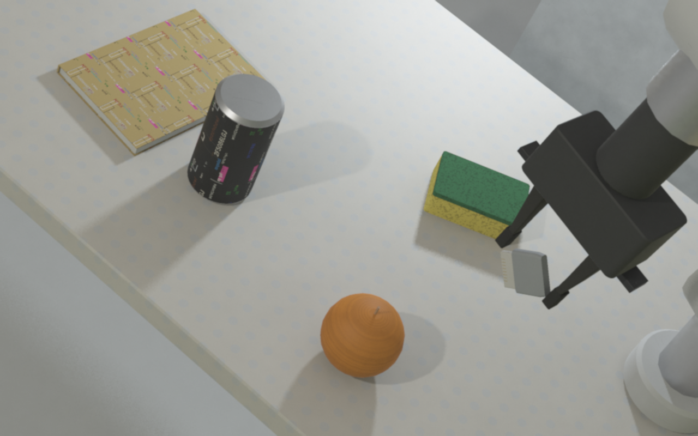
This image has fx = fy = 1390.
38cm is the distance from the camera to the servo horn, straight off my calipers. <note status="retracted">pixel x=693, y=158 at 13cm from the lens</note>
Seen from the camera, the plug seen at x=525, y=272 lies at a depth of 104.5cm.
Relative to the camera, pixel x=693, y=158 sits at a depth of 258.5cm.
